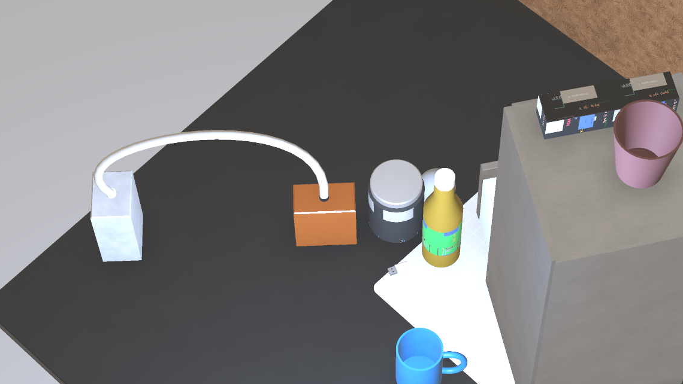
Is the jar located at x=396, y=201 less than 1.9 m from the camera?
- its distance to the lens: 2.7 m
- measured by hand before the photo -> No
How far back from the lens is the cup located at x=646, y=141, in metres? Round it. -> 2.3 m
